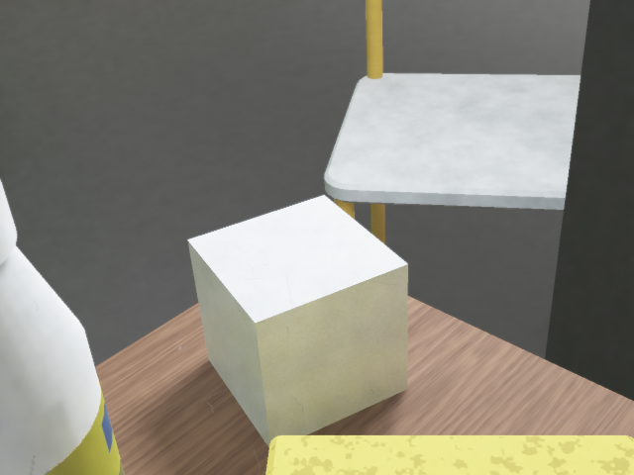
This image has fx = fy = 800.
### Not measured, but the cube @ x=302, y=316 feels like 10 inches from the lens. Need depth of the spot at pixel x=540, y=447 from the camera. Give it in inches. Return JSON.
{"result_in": 8}

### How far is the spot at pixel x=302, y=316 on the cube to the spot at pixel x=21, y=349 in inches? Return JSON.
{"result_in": 4}

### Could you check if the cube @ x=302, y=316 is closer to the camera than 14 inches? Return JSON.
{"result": true}

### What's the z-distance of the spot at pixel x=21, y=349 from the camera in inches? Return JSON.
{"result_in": 5}

